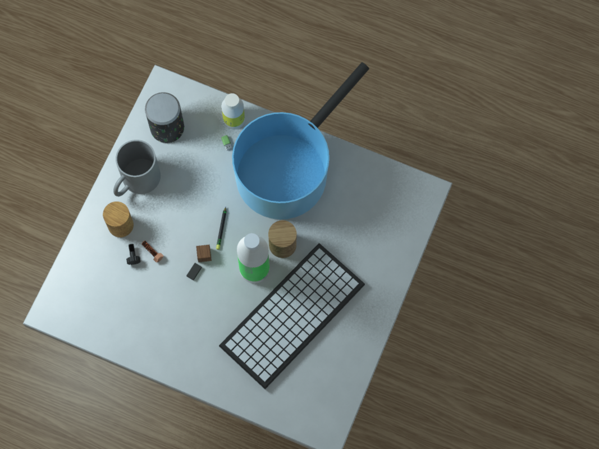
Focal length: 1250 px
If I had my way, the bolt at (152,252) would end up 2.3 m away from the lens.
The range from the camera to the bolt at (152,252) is 2.6 m.
